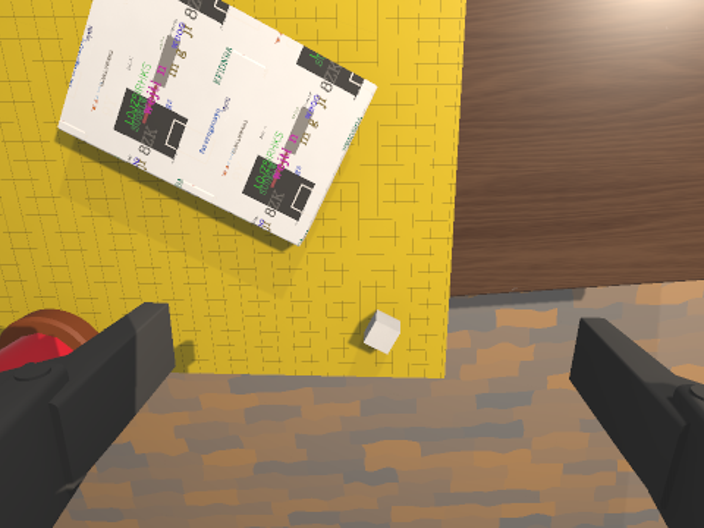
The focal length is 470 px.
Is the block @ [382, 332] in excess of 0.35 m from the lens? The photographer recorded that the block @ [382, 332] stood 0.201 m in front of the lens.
no

